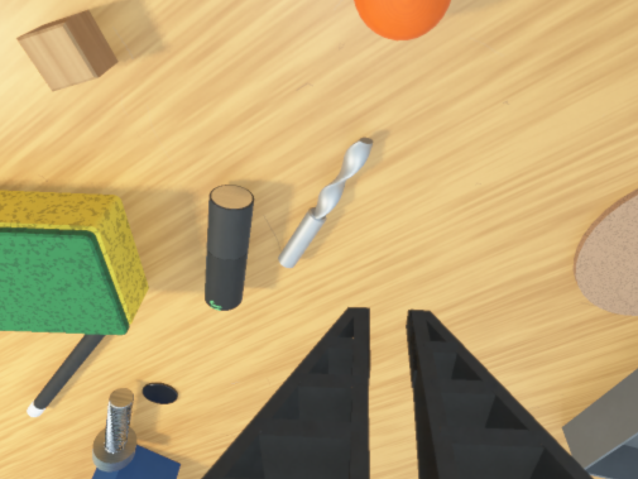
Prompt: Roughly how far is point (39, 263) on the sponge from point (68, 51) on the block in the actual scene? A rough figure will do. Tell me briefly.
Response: Roughly 10 centimetres in a straight line.

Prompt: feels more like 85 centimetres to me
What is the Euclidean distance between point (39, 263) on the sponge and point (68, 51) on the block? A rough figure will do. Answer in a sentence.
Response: It comes to 10 centimetres.

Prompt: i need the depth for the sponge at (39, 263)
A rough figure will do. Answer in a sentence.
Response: The camera is 23 centimetres from the sponge at (39, 263).

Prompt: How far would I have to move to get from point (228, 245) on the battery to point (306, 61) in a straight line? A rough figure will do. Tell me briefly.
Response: Close to 9 centimetres.

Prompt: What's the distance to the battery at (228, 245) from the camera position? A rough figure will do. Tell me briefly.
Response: Approximately 23 centimetres.

